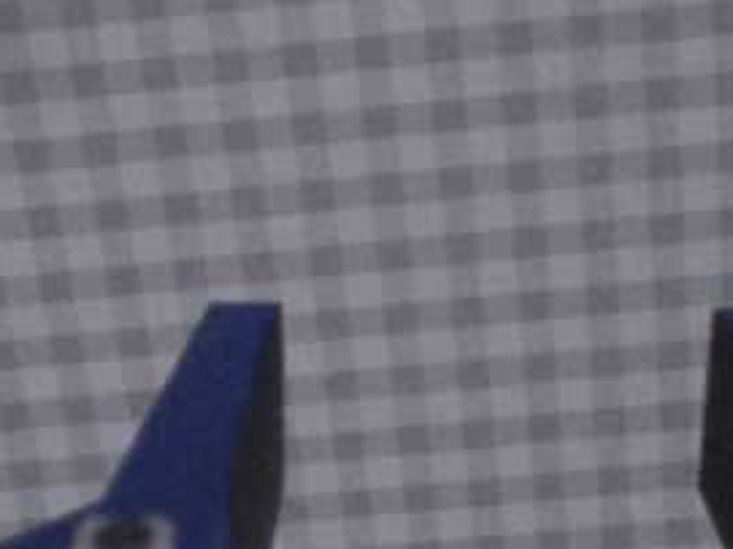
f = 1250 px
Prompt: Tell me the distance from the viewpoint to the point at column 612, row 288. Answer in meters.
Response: about 0.232 m

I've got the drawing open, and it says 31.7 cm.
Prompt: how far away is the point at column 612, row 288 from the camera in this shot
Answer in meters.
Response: 0.317 m

